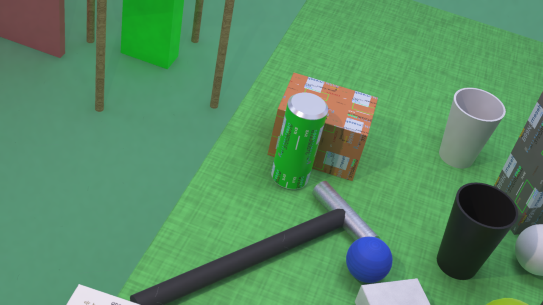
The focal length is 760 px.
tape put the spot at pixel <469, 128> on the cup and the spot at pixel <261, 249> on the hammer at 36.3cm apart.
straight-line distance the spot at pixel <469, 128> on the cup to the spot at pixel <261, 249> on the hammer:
36.3cm
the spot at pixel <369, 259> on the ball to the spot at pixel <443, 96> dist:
45.6cm
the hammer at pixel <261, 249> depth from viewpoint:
92.5cm
